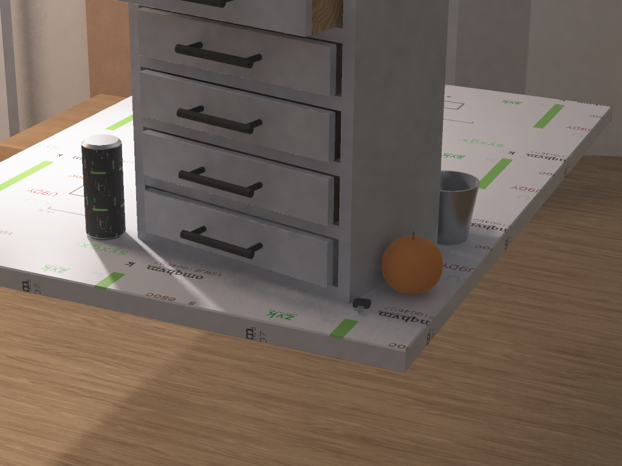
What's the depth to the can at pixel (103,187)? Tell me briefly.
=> In camera coordinates, the can at pixel (103,187) has a depth of 1.84 metres.
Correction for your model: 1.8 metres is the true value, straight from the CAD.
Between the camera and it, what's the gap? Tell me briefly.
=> The can at pixel (103,187) sits 1.8 metres from the camera.
